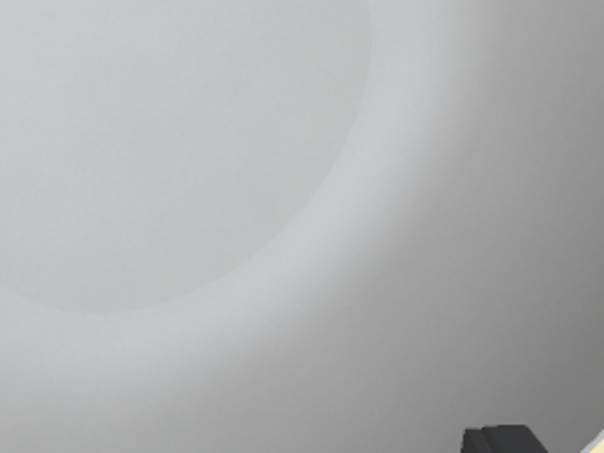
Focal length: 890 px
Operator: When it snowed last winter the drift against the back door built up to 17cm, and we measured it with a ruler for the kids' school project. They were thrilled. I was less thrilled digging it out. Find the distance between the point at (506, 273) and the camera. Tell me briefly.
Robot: The depth is 17.2cm.
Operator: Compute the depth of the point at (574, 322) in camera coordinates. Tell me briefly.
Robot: I'd say 17.1cm.
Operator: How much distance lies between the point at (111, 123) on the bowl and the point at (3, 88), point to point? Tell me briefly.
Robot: Estimated: 1.8cm.
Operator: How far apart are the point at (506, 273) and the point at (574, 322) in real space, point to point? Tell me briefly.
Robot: Approximately 1.4cm.
